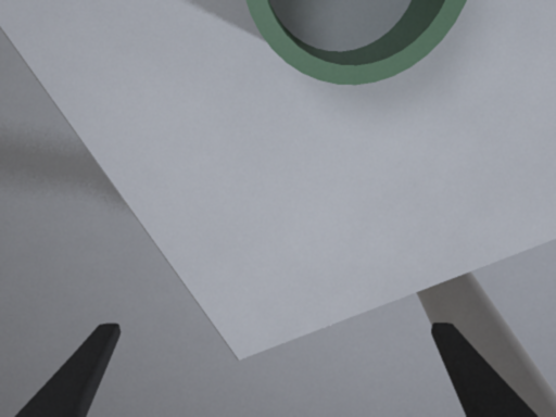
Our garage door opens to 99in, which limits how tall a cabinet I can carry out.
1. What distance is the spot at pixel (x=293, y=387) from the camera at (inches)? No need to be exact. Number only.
51
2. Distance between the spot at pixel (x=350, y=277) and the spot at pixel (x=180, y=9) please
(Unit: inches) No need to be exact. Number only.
7
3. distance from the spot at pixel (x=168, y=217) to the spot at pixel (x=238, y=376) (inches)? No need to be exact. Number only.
44
